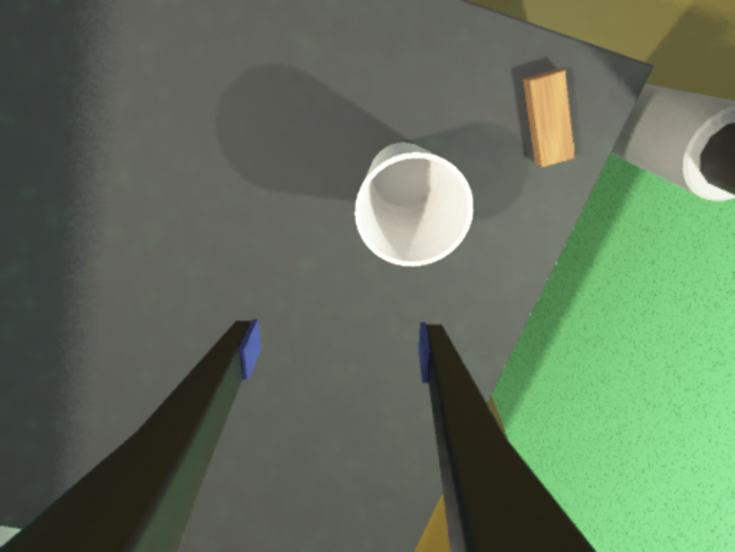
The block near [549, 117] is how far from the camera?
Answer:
About 18.2 inches.
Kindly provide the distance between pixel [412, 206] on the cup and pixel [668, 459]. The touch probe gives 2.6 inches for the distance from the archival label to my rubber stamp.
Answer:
I get 22.4 inches.
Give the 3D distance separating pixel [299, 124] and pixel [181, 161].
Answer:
Close to 4.7 inches.
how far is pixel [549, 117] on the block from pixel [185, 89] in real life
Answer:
Approximately 12.9 inches.
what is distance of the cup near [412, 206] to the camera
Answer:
Roughly 19.9 inches.
